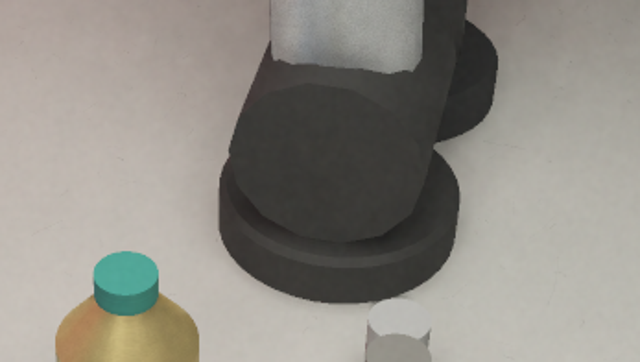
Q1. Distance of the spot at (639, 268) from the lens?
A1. 1023 mm.

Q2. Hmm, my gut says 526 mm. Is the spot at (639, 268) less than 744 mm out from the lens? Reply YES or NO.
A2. NO.

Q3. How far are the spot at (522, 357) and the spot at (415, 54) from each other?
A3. 176 mm.

